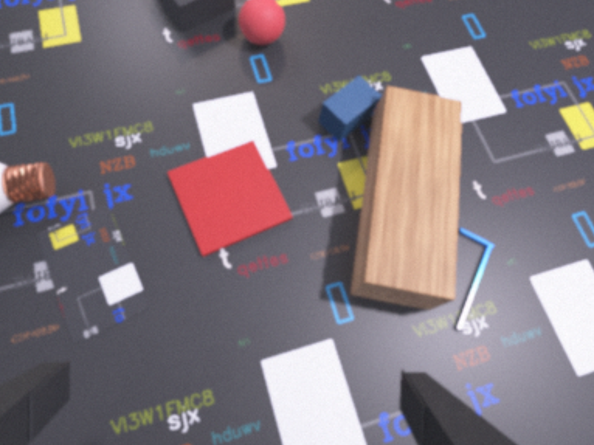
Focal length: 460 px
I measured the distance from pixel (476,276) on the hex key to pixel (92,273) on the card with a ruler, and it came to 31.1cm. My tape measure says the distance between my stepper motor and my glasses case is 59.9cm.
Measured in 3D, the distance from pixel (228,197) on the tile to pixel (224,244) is 4.1cm.
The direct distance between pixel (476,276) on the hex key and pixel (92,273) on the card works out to 31.1cm.
